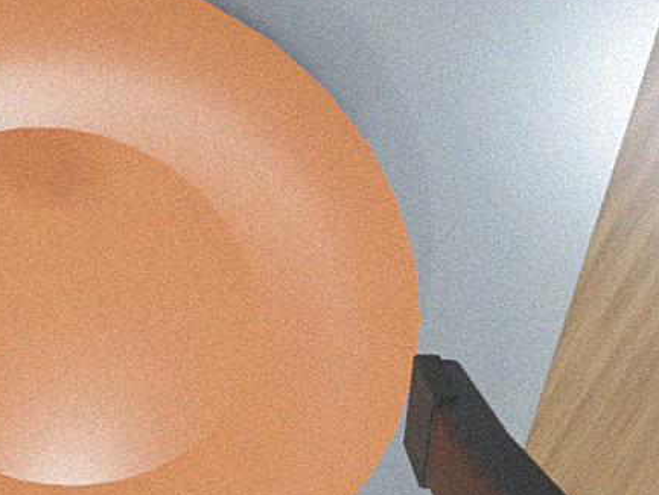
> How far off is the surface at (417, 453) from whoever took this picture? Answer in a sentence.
Its depth is about 16.5 centimeters.
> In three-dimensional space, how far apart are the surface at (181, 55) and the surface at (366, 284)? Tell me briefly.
About 9.4 centimeters apart.
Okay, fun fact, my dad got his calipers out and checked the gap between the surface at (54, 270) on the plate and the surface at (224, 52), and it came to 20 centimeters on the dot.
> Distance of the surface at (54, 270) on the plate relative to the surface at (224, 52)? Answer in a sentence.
I get 20 centimeters.
